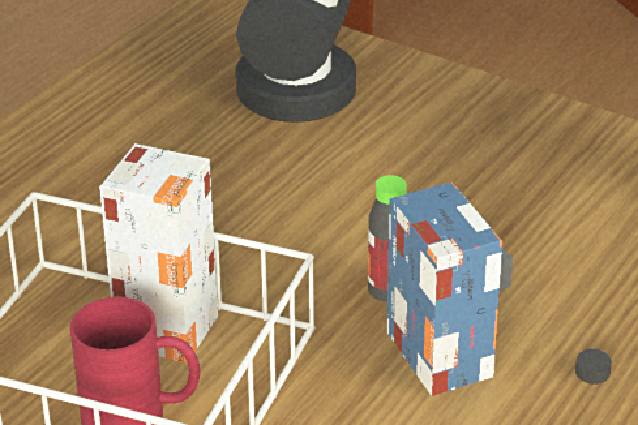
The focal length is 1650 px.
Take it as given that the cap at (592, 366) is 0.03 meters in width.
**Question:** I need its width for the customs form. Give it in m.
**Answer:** 0.03 meters.

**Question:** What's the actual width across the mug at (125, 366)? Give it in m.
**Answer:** 0.11 meters.

